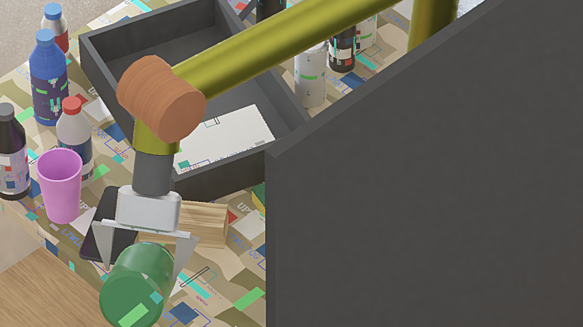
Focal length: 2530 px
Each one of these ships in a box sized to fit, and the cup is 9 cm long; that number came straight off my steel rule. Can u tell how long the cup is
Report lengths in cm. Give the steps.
True span: about 9.0 cm (given)
So the length is 9.0 cm.
